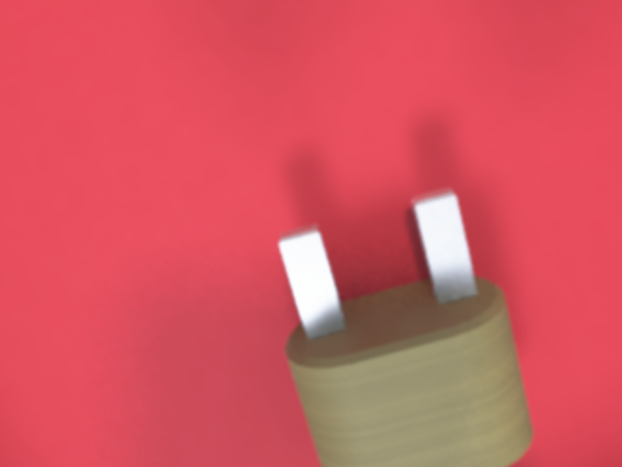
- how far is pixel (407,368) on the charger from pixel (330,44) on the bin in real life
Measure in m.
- 0.053 metres
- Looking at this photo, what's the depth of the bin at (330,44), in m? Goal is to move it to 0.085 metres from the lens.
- 0.127 metres
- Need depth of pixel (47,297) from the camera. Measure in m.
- 0.139 metres
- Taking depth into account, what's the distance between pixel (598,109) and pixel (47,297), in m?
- 0.1 metres
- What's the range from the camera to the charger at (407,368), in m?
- 0.121 metres
